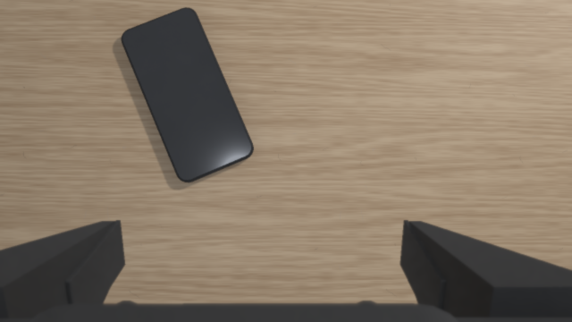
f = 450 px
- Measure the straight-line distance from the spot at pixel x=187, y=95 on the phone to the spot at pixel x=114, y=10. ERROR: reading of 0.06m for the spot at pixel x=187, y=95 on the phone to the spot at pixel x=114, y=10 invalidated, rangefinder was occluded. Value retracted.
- 0.1m
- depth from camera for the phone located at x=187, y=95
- 0.39m
